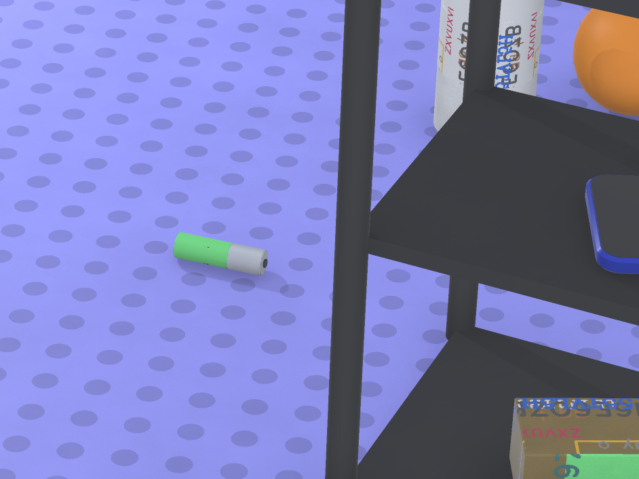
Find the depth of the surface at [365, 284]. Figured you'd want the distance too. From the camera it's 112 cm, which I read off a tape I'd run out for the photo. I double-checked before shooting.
112 cm.
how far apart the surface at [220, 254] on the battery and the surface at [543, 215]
Approximately 28 cm.
